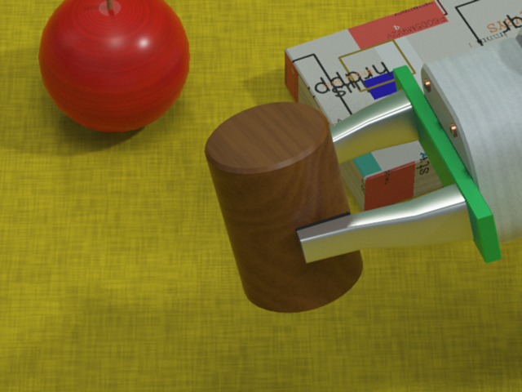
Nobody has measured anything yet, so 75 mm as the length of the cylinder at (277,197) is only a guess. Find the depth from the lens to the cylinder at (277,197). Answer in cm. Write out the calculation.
Physical size: about 7.4 cm
Edge pixels: (258, 105), (309, 310)
Apparent size = sqrt((309 - 258)^2 + (310 - 105)^2) = 211 px
Focal length: about 2140 px
Depth = focal length * physical size / apparent size = 2140 * 7.4 / 211 = 75.1 cm
